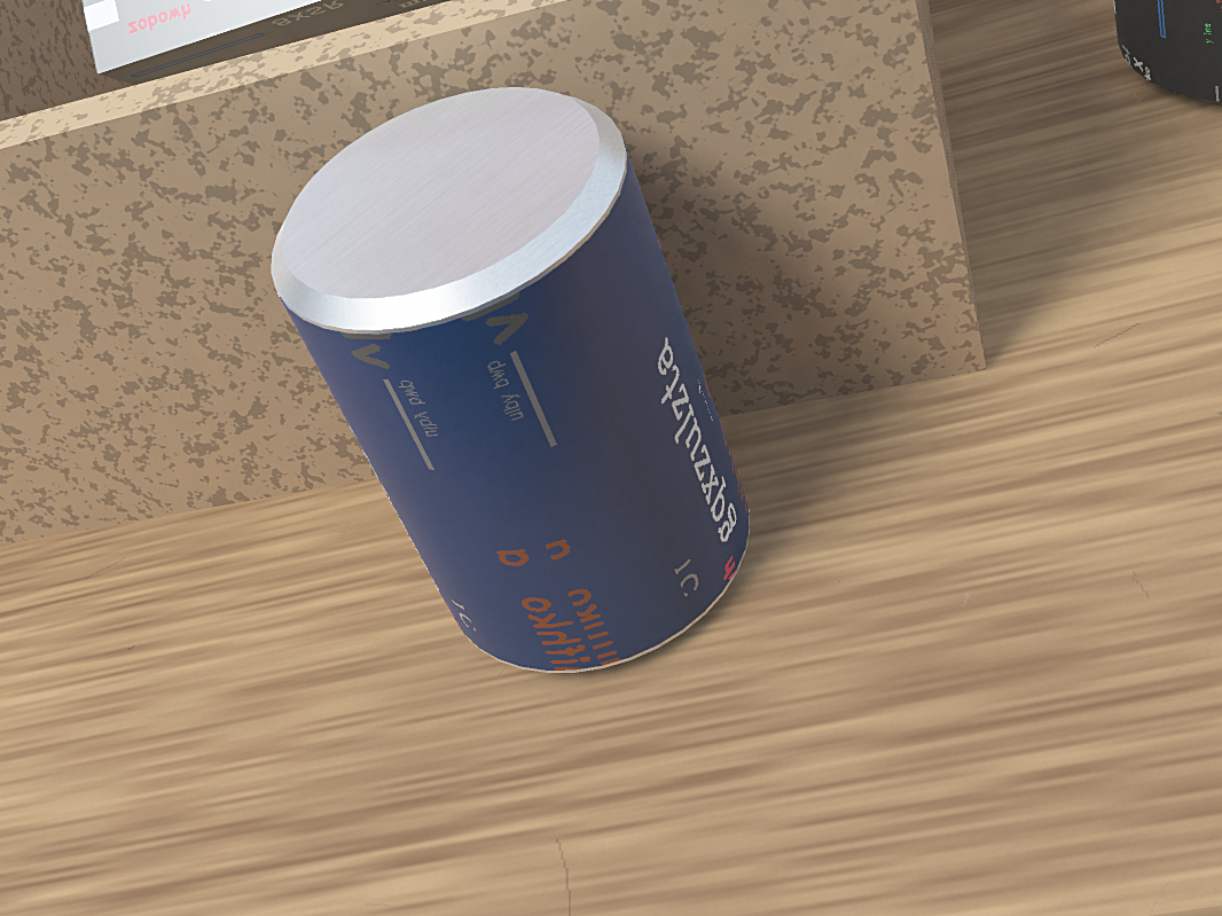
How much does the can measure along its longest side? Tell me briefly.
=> 126 millimeters.
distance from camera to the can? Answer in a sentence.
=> That's 311 millimeters.
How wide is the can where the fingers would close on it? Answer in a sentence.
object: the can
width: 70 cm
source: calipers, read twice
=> That 70 cm doesn't fit this picture. I'd estimate 70 millimeters.
